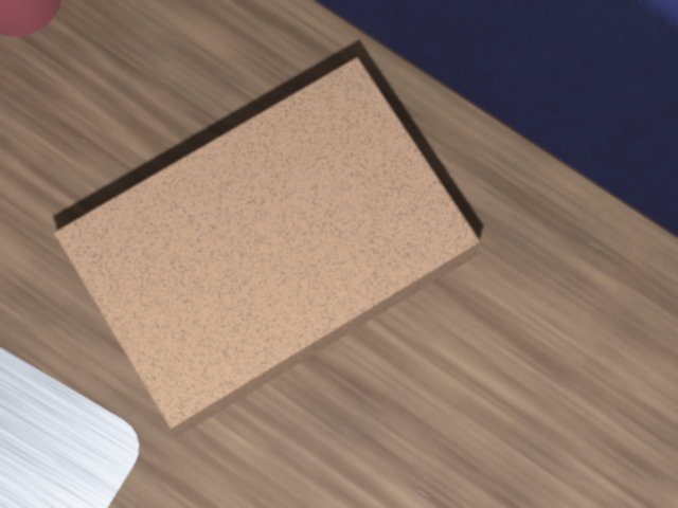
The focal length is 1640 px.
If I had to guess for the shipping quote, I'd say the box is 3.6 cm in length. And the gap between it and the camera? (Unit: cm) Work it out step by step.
Actual span ~ 17.3 cm
Endpoints: (115, 334), (420, 151)
Span in pixels = sqrt((420 - 115)**2 + (334 - 151)**2) = 356 px
Depth = focal length * actual span / span in pixels = 1640 * 17.3 / 356 = 79.7 cm
